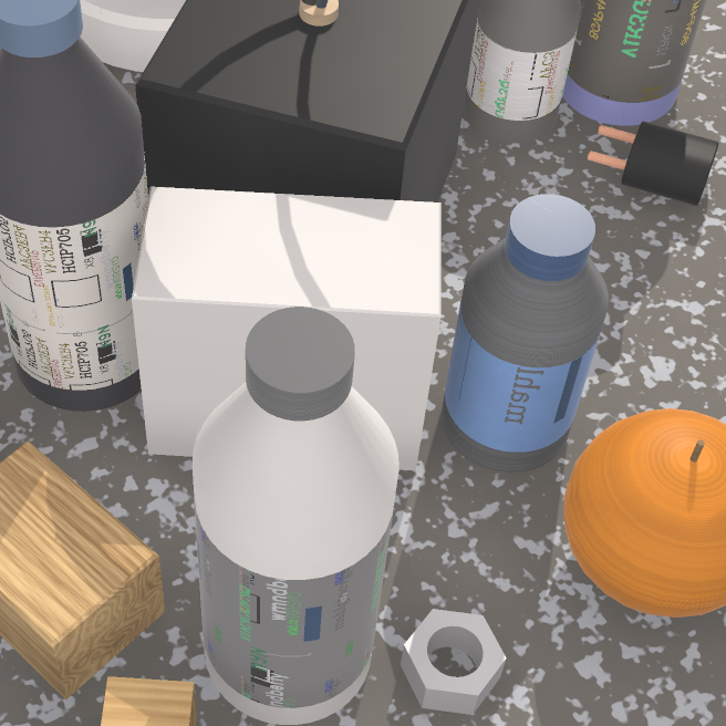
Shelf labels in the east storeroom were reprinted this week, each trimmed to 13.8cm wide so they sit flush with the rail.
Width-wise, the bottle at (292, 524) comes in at 6cm.
